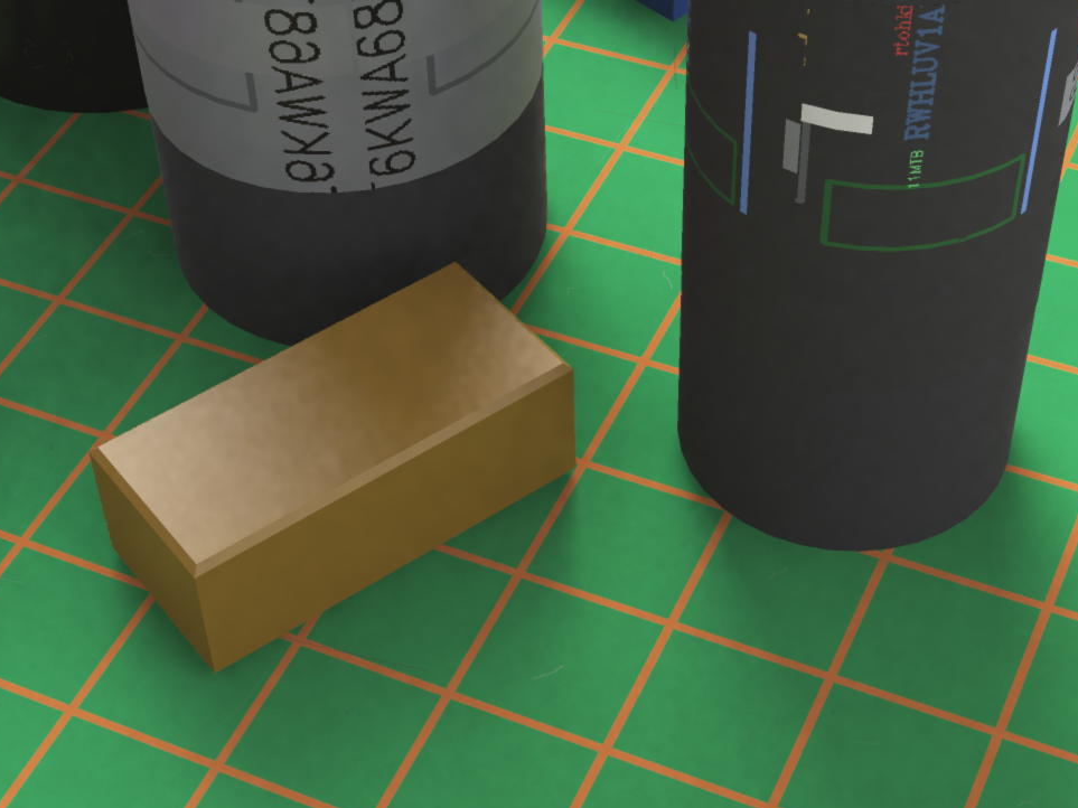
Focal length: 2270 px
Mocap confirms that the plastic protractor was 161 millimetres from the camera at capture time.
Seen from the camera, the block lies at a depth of 378 millimetres.
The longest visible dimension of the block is 81 millimetres.
